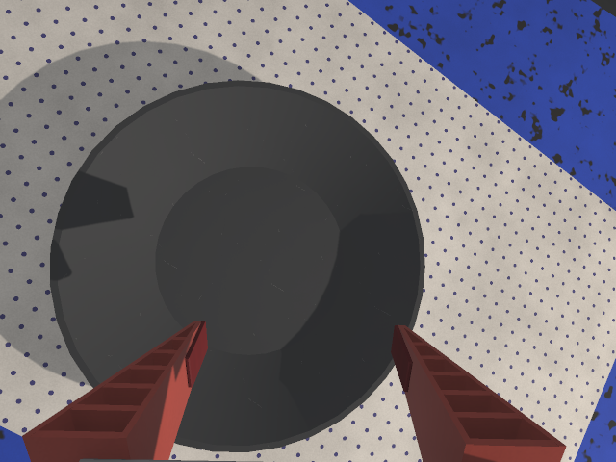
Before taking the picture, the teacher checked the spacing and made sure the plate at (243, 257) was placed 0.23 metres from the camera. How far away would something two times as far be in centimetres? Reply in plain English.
That would be 46cm.

